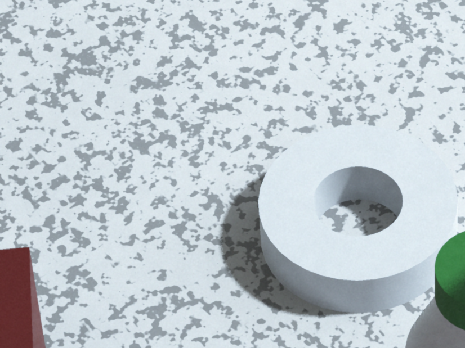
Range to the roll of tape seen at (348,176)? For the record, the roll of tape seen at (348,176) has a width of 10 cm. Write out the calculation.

True span = 10.0 cm (as stated)
Edge pixels: (260, 225), (457, 212)
Apparent span = √((457 - 260)² + (225 - 212)²) = 197 px
Focal length ≈ 2990 px
Depth = focal length × true span / apparent span = 2990 × 10.0 / 197 = 151.8 cm
